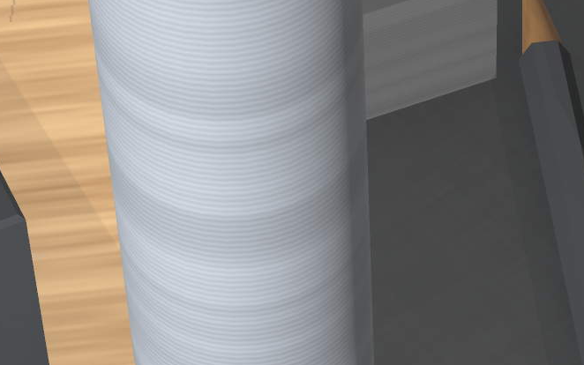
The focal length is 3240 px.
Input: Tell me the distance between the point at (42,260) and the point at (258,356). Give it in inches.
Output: ~9.9 in
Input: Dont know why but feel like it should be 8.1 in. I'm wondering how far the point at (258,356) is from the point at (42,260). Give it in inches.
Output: About 9.9 in, straight-line.
